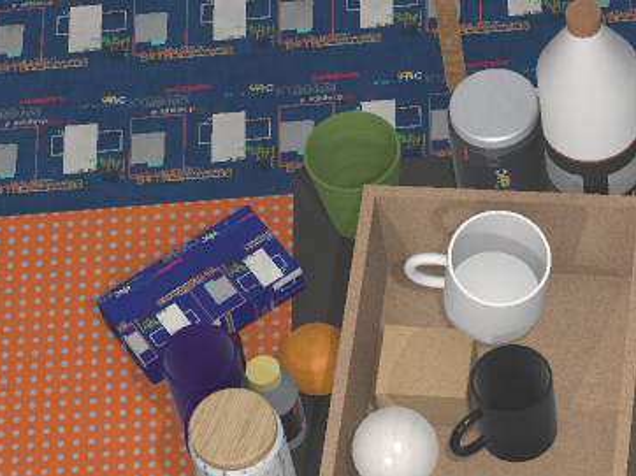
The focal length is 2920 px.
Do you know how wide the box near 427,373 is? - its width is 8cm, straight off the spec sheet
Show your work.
Actual span ≈ 8.0 cm (as stated)
No estimate is needed, so the answer is 8.0 cm.
